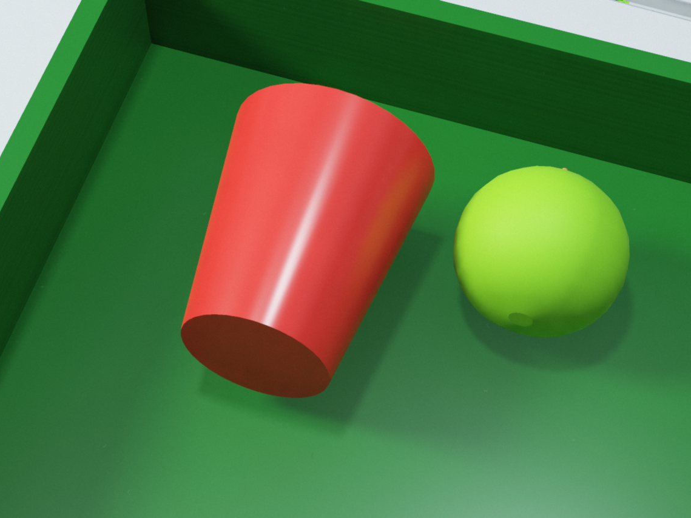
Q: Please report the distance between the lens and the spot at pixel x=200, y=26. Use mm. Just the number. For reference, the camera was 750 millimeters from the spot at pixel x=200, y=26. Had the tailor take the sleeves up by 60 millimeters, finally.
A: 750
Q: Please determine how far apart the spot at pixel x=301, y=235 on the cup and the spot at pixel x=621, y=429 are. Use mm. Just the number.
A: 166
